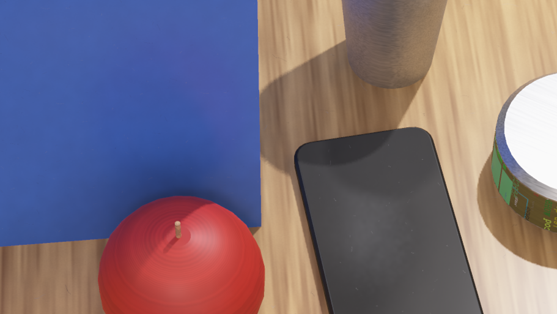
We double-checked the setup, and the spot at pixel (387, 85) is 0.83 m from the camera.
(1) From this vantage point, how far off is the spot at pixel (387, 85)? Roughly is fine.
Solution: 0.83 m
